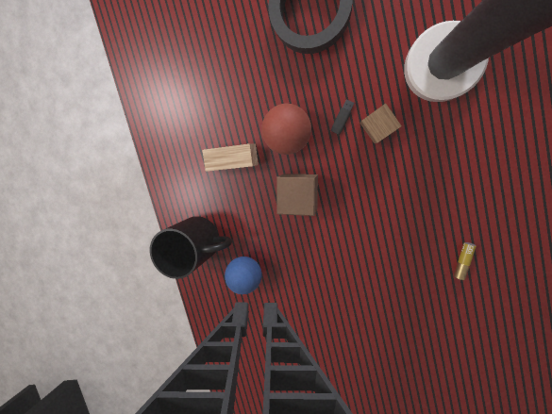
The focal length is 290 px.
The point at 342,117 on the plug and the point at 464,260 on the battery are 25.4 cm apart.
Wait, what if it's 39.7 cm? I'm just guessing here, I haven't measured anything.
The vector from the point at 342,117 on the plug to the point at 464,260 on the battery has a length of 25.4 cm.
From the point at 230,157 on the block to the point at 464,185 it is 32.1 cm.
